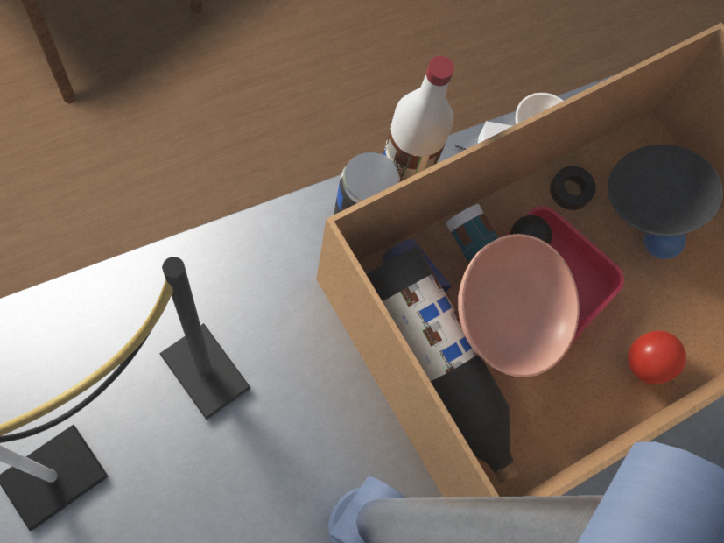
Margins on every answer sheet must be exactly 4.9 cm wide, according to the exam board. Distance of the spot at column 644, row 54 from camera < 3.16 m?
Yes.
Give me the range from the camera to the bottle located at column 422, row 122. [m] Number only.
1.085
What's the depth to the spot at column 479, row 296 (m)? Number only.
1.129
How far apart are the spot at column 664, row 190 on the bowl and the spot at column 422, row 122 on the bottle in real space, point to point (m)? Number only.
0.414
